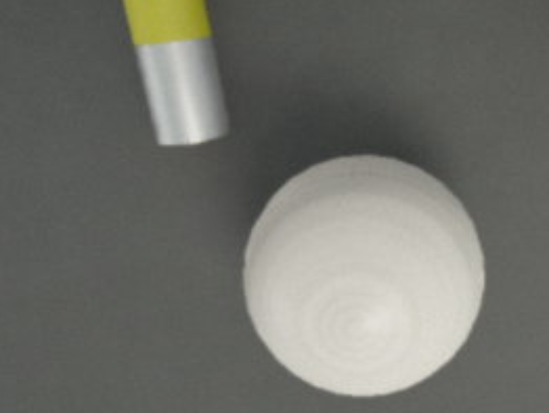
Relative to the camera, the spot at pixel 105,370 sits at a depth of 26.2 cm.
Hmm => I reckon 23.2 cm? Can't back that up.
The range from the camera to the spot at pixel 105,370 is 26.2 cm.
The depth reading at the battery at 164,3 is 19.7 cm.
